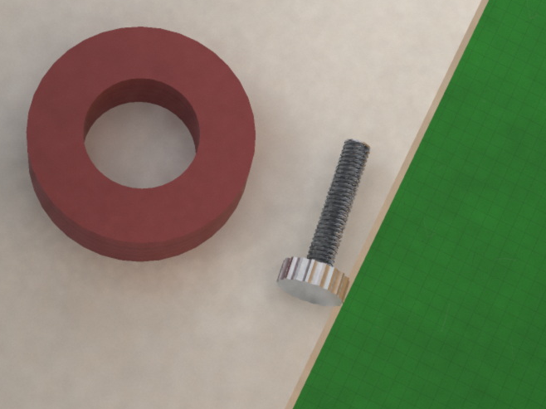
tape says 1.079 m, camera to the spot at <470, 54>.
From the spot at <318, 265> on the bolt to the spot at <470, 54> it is 0.641 m.
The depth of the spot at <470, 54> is 1.079 m.
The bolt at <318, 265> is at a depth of 0.453 m.
